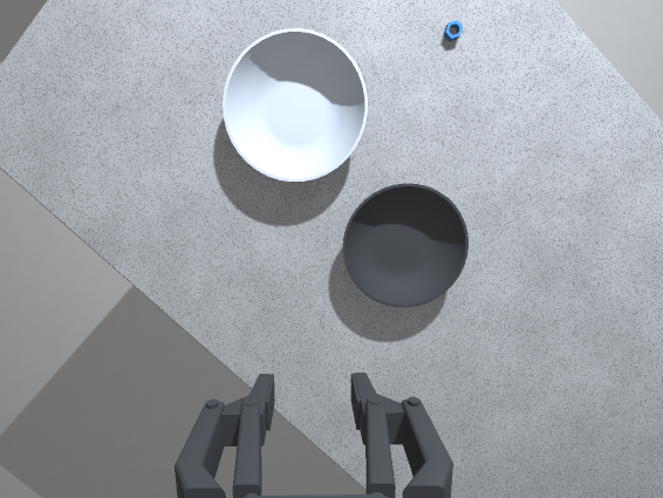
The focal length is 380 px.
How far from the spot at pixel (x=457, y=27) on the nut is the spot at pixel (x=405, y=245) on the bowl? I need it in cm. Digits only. 23.8
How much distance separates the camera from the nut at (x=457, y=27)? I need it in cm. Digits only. 42.6
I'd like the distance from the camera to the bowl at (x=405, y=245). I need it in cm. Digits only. 45.4
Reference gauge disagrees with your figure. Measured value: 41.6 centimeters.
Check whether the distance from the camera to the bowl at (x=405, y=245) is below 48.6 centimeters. yes
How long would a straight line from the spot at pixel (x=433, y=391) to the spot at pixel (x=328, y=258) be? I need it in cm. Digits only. 19.9
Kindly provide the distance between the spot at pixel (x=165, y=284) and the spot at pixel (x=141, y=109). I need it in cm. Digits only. 18.7
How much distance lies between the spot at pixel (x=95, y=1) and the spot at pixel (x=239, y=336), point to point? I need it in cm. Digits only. 37.5
